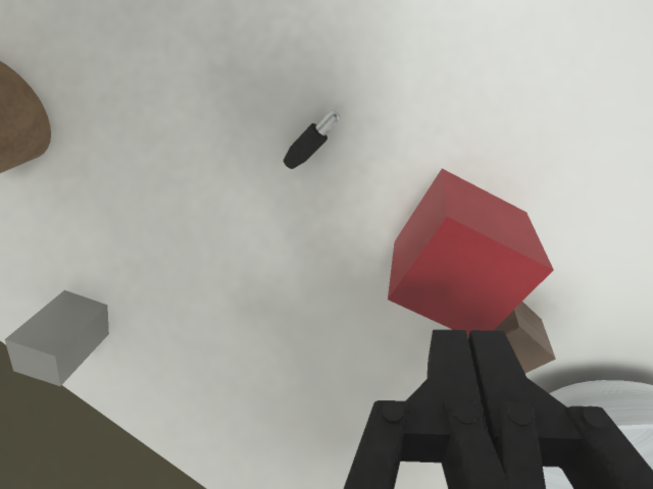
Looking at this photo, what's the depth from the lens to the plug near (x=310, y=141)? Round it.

6 inches

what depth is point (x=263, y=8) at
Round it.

6 inches

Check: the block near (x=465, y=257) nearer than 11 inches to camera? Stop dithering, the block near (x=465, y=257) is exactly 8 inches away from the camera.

Yes

